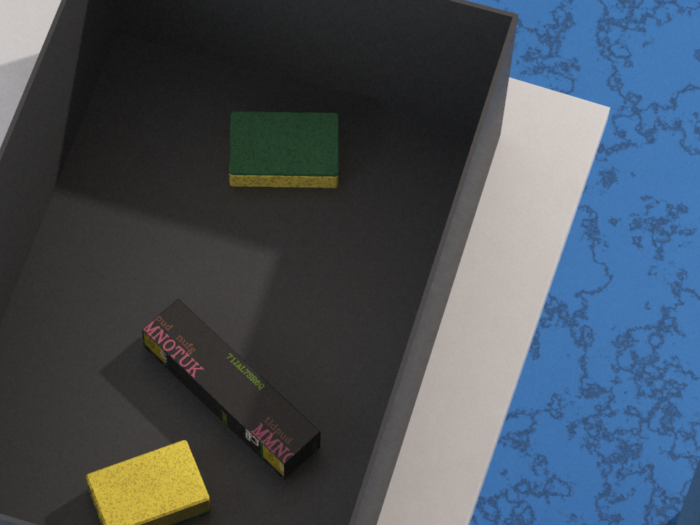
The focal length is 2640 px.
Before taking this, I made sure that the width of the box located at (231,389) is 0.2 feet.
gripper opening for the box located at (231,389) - 0.2 feet
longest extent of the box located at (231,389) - 0.7 feet
